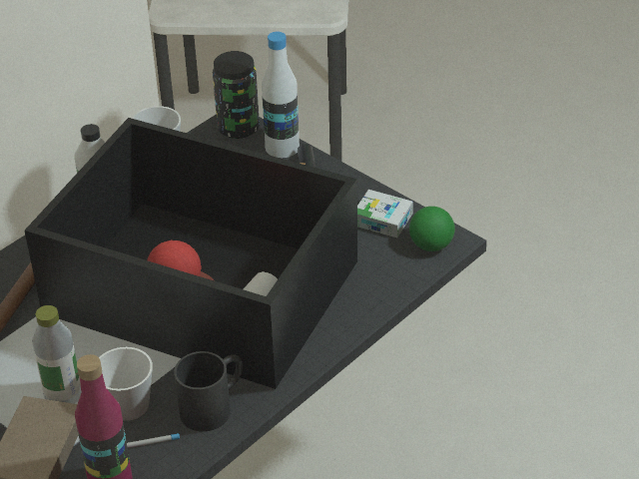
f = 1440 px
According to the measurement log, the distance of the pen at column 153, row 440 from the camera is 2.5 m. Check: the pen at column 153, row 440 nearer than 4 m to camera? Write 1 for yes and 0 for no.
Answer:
1
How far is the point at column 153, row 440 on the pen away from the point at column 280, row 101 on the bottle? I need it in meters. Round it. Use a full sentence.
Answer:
A string stretched from the point at column 153, row 440 on the pen to the point at column 280, row 101 on the bottle would measure 0.8 m.
